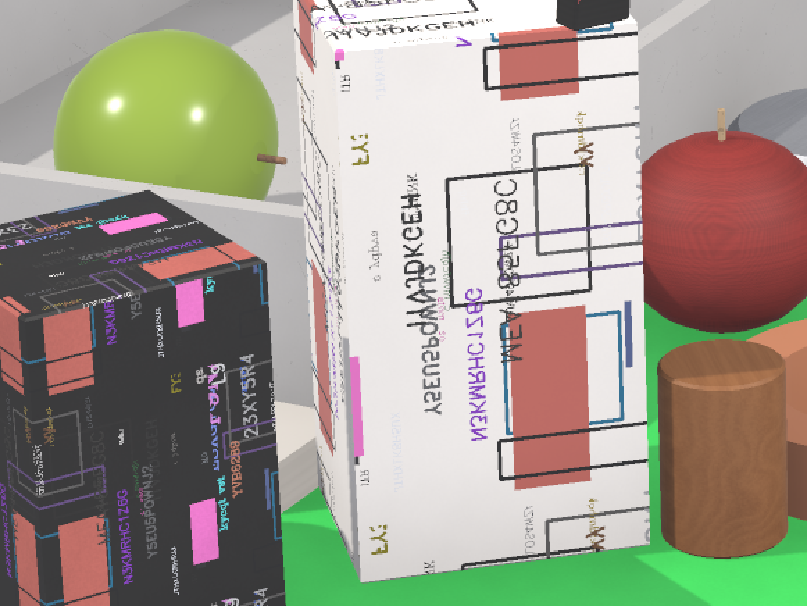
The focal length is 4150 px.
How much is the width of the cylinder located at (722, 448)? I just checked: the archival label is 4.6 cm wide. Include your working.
Distance from the camera ≈ 118.6 cm
Edge pixels: (660, 449), (786, 447)
Apparent span = √((786 - 660)² + (449 - 447)²) = 126 px
True span = distance from the camera × apparent span / focal length = 118.6 × 126 / 4150 = 3.6 cm
